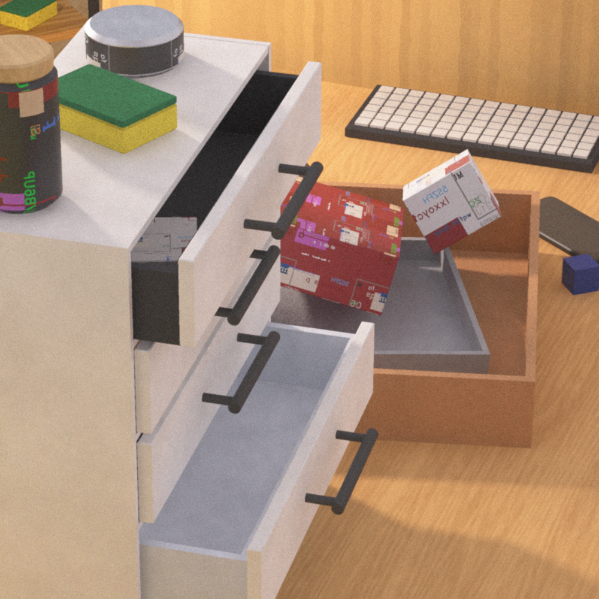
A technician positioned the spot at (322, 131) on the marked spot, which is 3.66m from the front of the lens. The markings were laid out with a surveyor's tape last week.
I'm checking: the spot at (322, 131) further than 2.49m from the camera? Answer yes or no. yes
